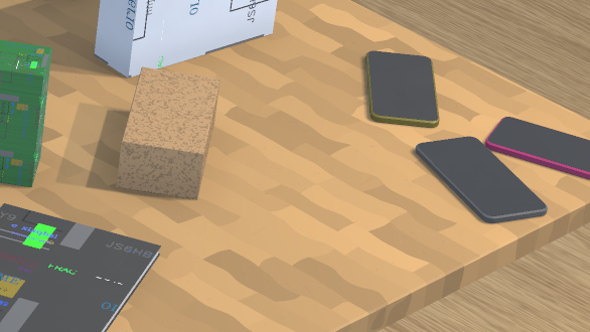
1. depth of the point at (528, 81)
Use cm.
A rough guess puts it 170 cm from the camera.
Roughly 491 cm from the viewpoint.
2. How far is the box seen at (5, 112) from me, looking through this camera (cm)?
311 cm.
